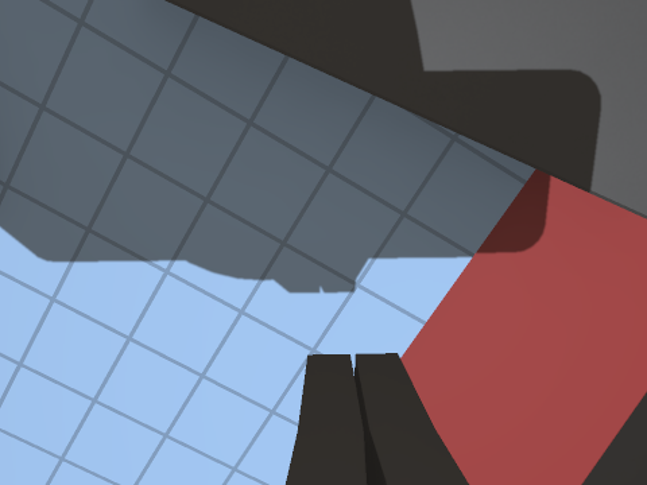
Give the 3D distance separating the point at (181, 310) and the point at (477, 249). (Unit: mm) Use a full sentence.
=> A straight line from the point at (181, 310) to the point at (477, 249) would be 90 mm long.
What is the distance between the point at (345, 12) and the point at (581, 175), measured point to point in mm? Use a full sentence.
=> The vector from the point at (345, 12) to the point at (581, 175) has a length of 69 mm.
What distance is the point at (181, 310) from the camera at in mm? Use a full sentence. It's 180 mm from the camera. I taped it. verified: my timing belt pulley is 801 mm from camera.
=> Seen from the camera, the point at (181, 310) lies at a depth of 180 mm.
